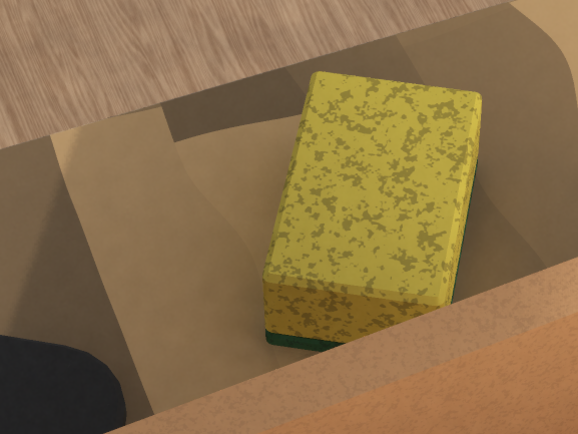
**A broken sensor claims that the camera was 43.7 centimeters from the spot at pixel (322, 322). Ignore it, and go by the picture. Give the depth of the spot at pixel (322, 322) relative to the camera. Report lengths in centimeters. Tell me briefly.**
Looks like 71.1 centimeters.

